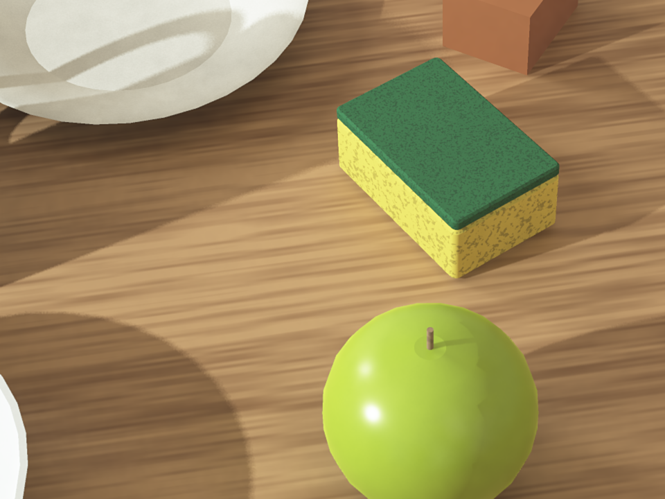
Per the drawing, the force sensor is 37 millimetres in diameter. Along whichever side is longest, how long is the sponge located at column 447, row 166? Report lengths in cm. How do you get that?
Depth: about 79.8 cm
Opposite edges: (372, 89), (524, 239)
Size in the image = sqrt((524 - 372)^2 + (239 - 89)^2) = 214 px
Focal length: about 1810 px
Physical size = depth * size in the image / focal length = 79.8 * 214 / 1810 = 9.4 cm
